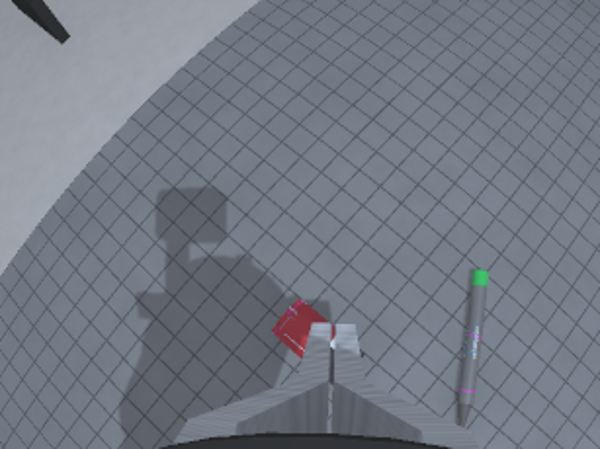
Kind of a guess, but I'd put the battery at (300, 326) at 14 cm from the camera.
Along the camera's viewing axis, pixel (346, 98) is 39.8 cm out.
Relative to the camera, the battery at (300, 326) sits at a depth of 31.3 cm.
